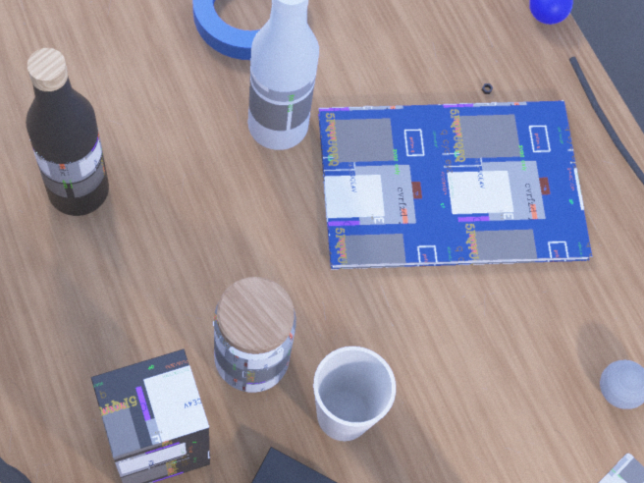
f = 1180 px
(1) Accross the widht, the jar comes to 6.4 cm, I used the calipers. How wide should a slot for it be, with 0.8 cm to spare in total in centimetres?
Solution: 7.2 cm
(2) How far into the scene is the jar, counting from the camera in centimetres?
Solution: 93 cm
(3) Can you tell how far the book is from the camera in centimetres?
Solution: 111 cm
